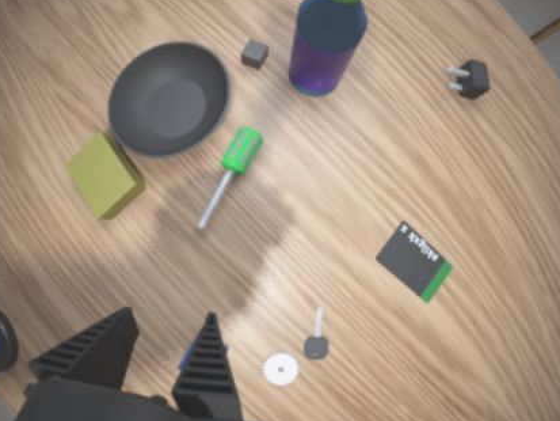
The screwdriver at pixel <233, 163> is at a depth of 12 inches.
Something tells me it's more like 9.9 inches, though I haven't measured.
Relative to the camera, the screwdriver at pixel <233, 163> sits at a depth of 12 inches.
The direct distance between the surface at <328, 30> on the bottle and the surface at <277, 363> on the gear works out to 12.3 inches.
